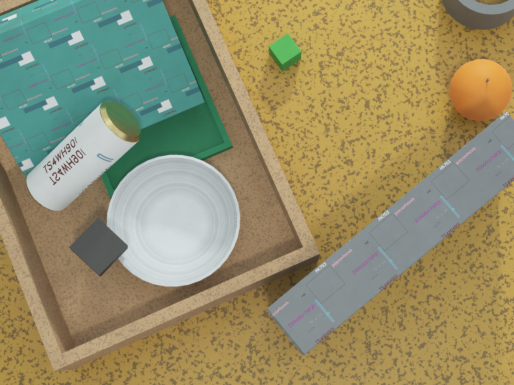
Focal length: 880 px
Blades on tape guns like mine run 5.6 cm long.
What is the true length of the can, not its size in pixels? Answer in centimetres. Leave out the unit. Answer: 14
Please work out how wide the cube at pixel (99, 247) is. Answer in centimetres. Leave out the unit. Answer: 4.5
